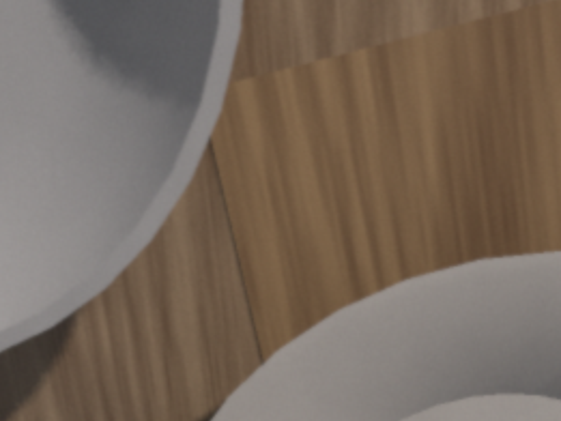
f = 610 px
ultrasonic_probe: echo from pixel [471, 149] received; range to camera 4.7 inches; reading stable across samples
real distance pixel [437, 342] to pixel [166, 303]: 2 inches
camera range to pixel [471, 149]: 4.7 inches
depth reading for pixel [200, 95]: 3.5 inches
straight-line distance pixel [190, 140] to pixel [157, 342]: 1.9 inches
